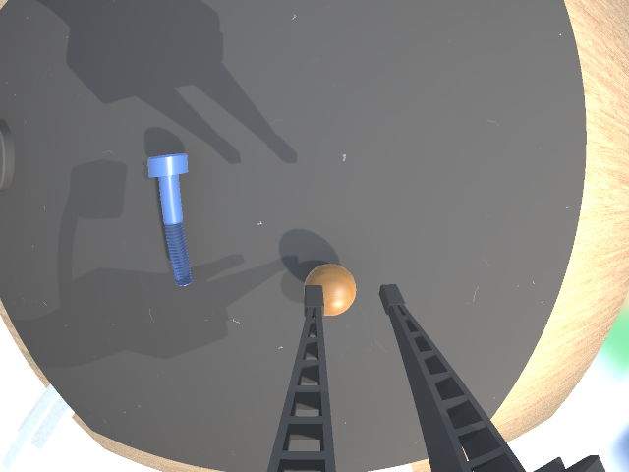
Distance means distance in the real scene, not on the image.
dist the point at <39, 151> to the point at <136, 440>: 61.5 centimetres
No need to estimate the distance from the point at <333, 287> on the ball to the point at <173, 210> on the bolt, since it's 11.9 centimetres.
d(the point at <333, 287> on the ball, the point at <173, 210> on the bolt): 11.9 centimetres
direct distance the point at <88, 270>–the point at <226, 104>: 21.9 centimetres
